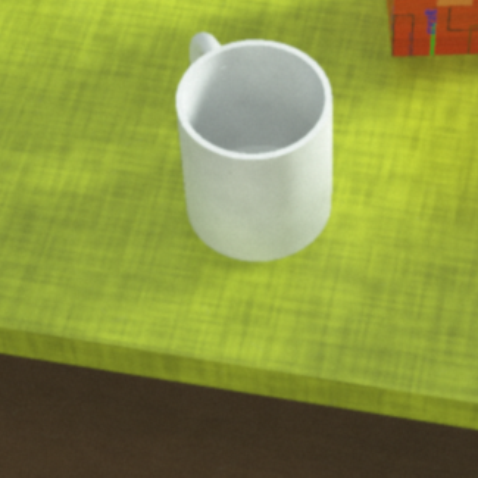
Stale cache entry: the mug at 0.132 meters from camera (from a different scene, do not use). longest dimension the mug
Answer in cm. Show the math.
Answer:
Depth ≈ 93.4 cm
Endpoints: (252, 261), (255, 41)
Span in the image = √((255 − 252)² + (261 − 41)²) = 220 px
Focal length ≈ 1790 px
Physical span = depth × span in the image / focal length = 93.4 × 220 / 1790 = 11.5 cm
